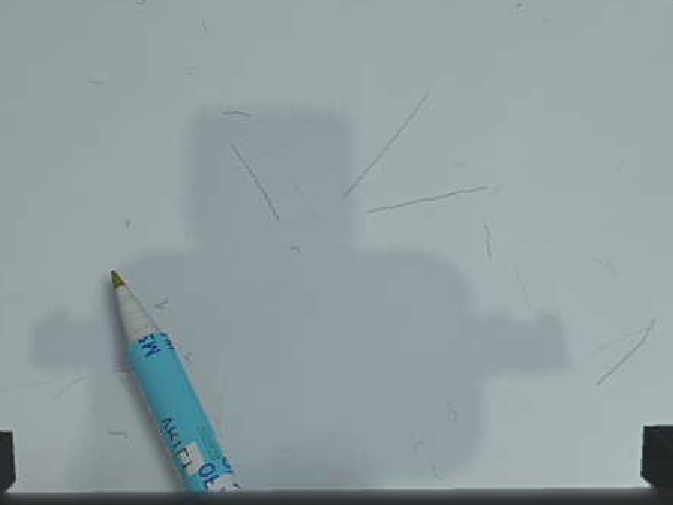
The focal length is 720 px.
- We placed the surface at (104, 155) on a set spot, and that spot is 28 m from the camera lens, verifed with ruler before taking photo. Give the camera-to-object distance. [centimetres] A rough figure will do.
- It looks closer to 28 cm, so I'd double-check that 28 m.
